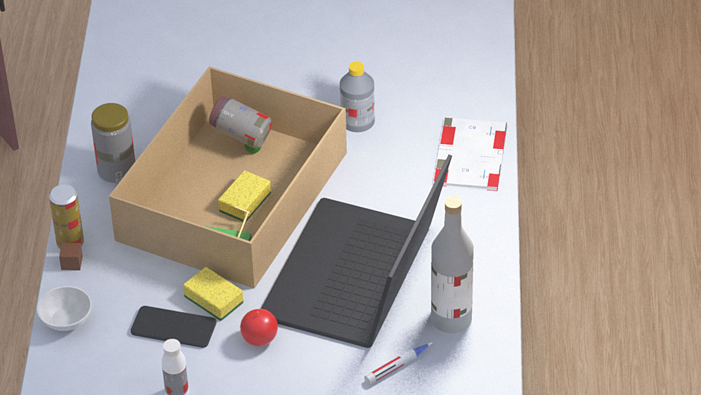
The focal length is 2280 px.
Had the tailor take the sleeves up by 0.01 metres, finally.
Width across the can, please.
About 0.05 metres.
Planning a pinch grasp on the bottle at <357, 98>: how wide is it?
0.07 metres
